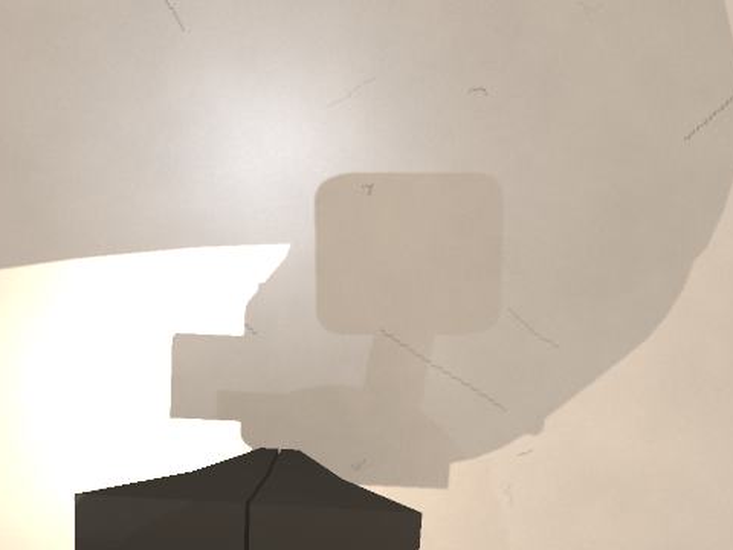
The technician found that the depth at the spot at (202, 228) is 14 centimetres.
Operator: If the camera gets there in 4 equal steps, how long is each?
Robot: 3.5 centimetres
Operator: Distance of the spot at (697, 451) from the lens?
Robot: 15.4 centimetres
